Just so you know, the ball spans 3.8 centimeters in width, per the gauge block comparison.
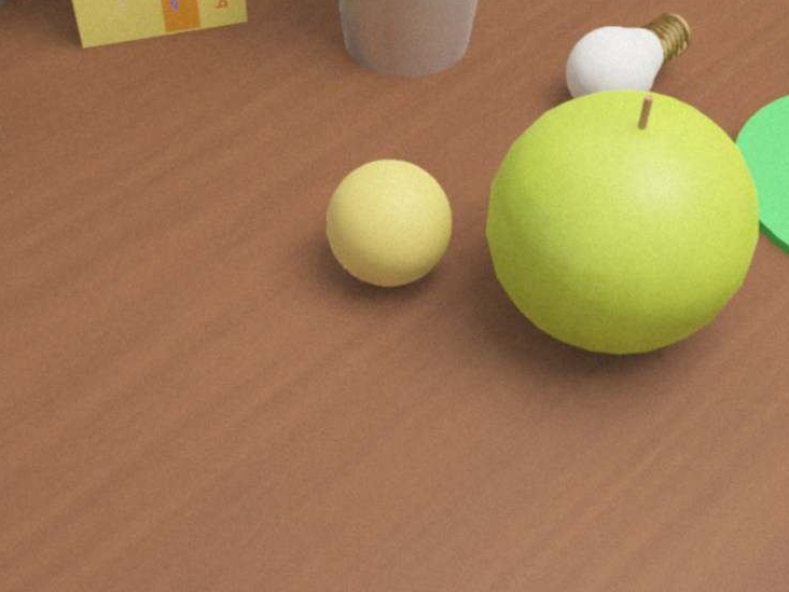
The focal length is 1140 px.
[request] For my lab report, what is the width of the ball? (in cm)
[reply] 3.8 centimeters, as you mentioned.
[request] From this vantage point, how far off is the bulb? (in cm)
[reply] 40.1 centimeters.
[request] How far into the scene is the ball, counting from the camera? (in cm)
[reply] The camera is 34.1 centimeters from the ball.
